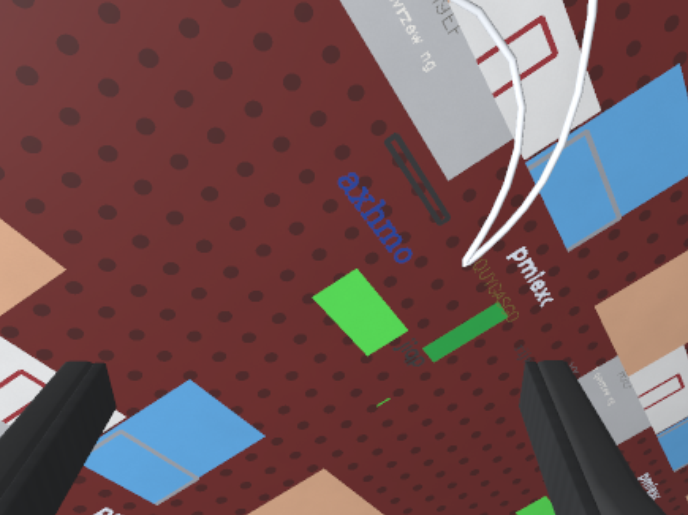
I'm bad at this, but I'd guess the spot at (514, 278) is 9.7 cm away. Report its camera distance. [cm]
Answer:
26.6 cm
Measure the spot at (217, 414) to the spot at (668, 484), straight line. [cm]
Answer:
32.9 cm
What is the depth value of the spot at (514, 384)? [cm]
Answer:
30.8 cm
